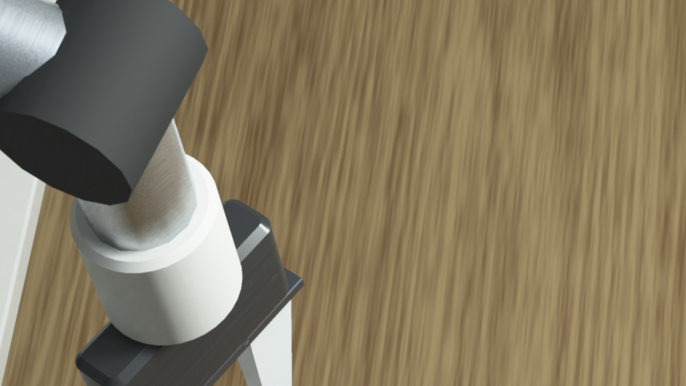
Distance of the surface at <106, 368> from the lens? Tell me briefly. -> 73.4cm, roughly.
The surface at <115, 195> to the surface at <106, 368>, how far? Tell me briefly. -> They're about 11.4cm apart.
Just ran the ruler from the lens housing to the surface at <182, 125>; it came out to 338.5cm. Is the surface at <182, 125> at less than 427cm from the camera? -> yes
